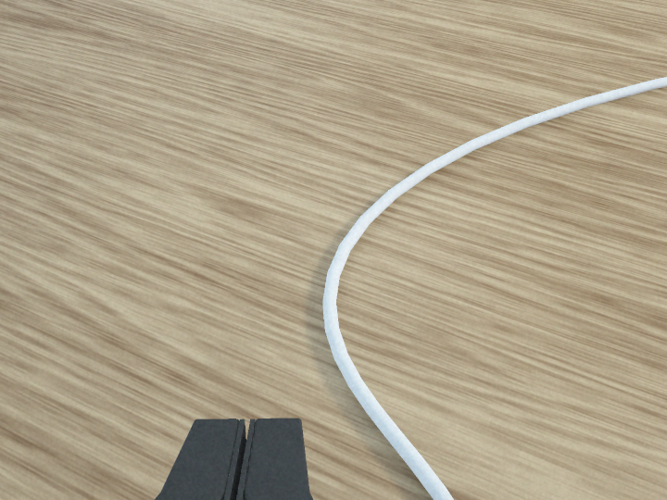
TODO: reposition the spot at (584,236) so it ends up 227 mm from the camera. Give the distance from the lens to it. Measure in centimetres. 26.6 cm
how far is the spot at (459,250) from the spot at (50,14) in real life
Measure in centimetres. 32.4 cm
